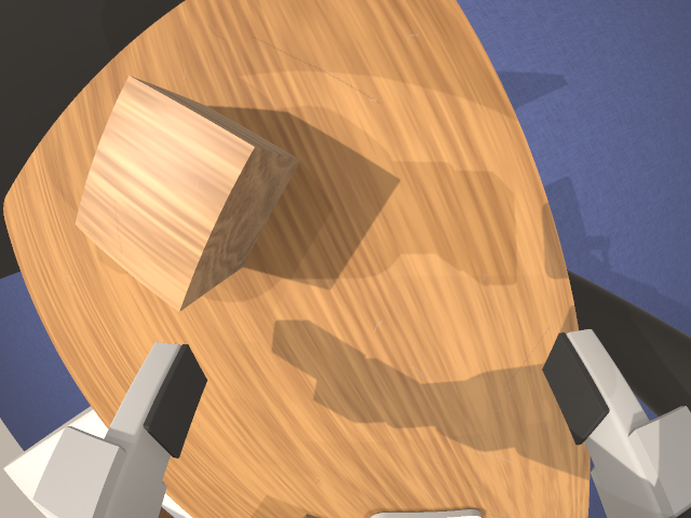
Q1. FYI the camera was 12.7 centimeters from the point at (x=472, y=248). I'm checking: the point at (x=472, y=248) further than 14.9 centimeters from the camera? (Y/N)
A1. N

